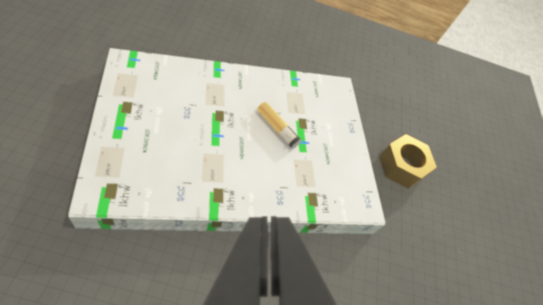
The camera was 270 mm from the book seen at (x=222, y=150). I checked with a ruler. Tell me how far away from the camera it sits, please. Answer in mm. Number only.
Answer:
270
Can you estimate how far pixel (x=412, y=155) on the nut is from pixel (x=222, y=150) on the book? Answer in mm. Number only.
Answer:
176
